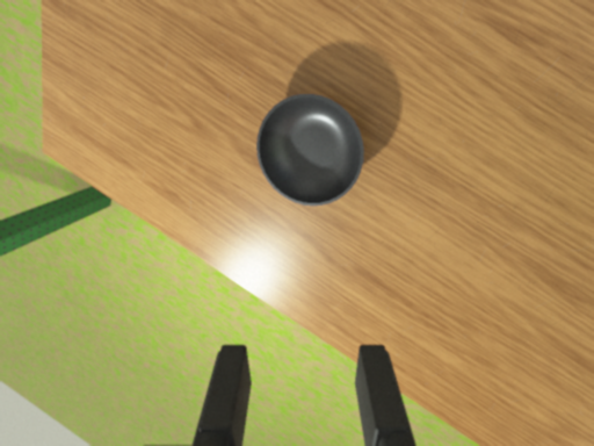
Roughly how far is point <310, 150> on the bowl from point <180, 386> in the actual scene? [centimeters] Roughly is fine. 234
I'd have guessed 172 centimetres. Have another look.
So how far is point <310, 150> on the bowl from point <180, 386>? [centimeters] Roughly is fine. 234
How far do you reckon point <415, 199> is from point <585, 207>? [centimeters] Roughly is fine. 14
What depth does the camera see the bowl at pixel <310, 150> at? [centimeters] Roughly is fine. 32
